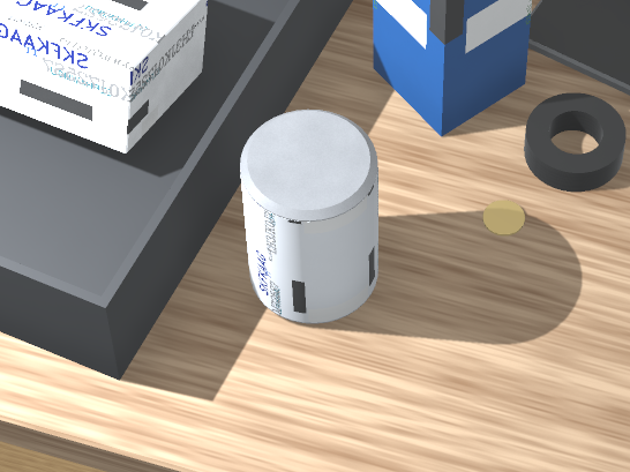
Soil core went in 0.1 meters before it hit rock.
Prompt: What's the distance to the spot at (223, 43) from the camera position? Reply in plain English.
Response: Roughly 1.395 meters from the viewpoint.

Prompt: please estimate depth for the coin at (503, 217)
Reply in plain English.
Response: Close to 1.317 meters.

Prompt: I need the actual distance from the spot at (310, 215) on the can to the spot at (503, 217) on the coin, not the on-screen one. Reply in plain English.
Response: Around 0.168 meters.

